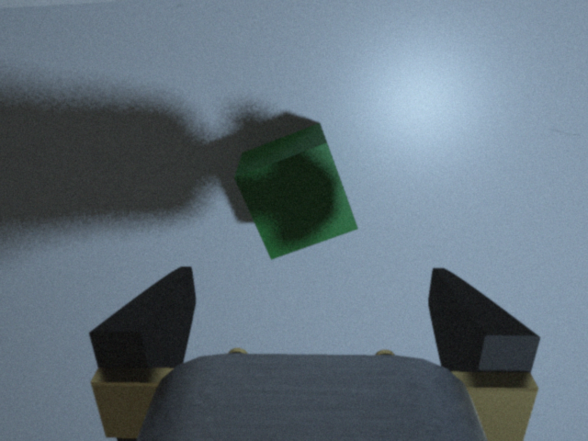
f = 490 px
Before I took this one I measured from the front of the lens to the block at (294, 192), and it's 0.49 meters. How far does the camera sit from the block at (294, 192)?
0.49 meters
